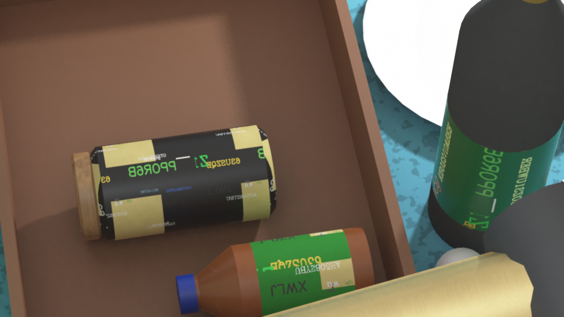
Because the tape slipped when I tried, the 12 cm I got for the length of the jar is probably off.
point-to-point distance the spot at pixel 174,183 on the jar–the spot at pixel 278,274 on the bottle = 11 cm
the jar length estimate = 15 cm
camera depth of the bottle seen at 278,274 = 138 cm
